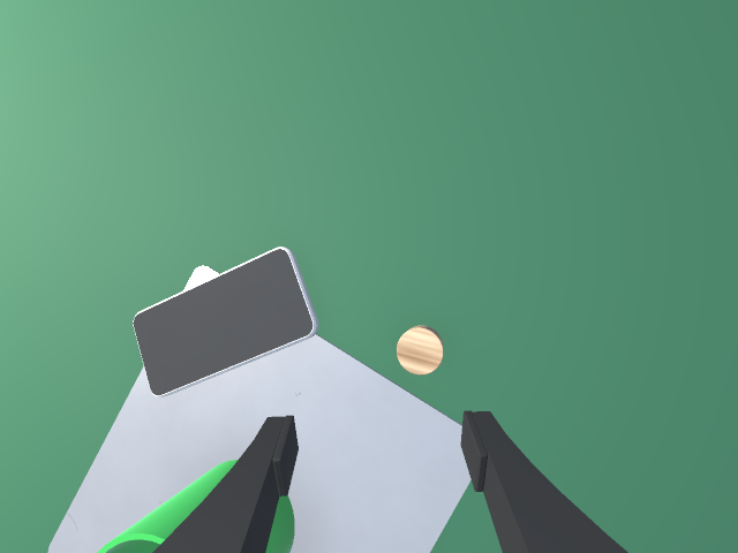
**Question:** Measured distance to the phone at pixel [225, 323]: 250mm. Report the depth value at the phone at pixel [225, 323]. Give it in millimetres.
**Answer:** 250mm.

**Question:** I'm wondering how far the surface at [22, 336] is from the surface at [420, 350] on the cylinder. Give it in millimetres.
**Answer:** 365mm.

